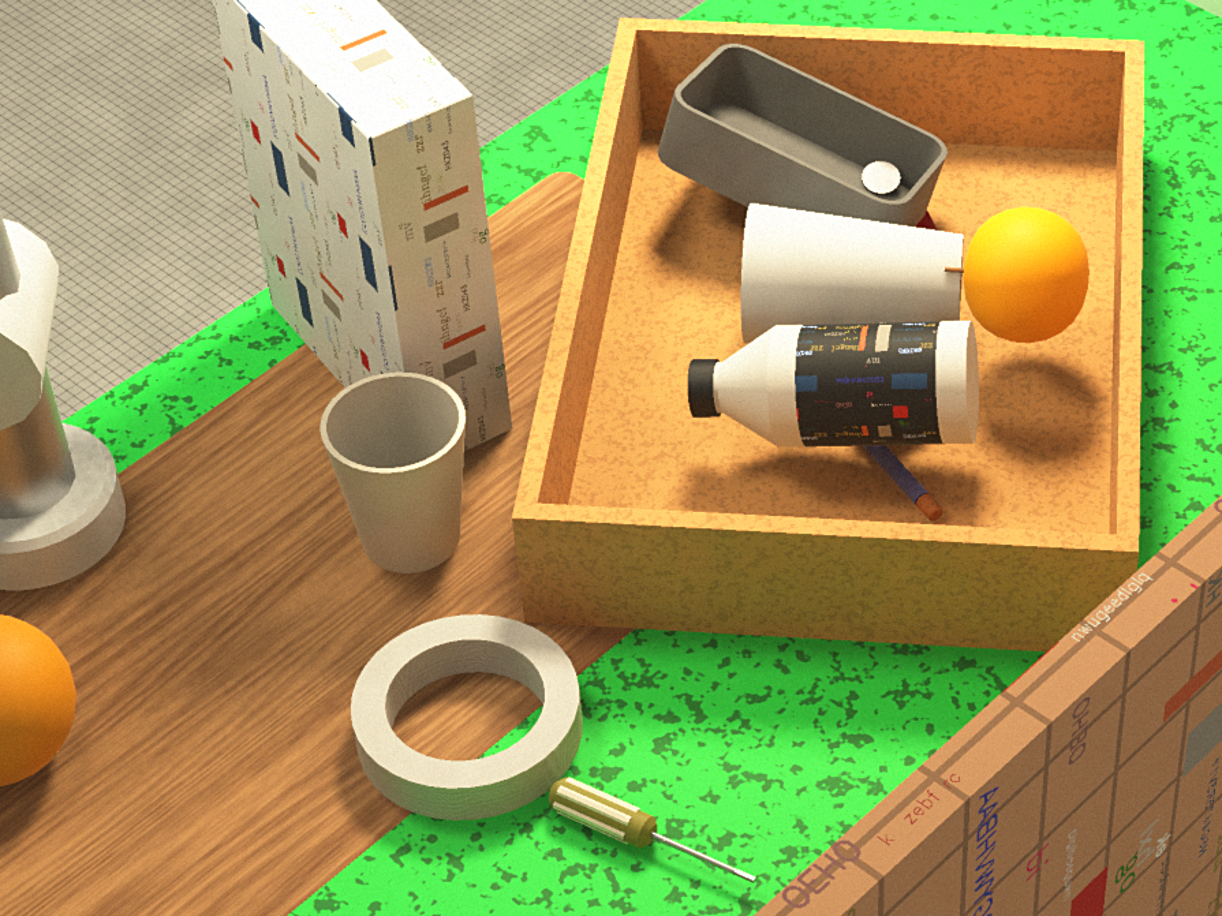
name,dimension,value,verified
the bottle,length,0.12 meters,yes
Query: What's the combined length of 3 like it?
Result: That would be 0.36 meters.
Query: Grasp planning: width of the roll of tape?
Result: 0.09 meters wide.
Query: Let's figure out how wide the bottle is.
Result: 0.05 meters wide.
